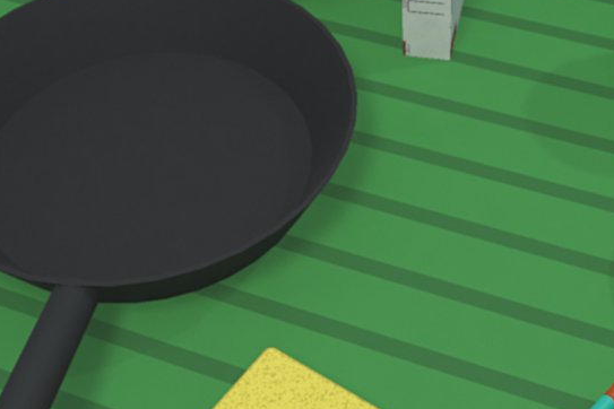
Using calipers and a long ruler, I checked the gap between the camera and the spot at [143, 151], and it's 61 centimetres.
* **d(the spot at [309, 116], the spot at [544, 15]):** 15.3 centimetres
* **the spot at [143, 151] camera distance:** 61 centimetres
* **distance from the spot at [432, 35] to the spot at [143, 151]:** 16.3 centimetres
